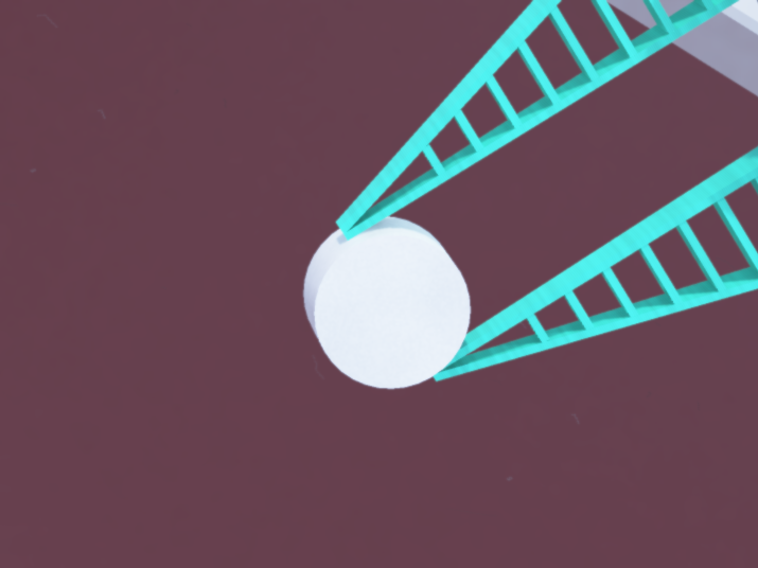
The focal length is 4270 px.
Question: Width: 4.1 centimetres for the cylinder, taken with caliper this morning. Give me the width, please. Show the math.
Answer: Physical size = 4.1 cm (as stated)
No estimate is needed, so the answer is 4.1 cm.
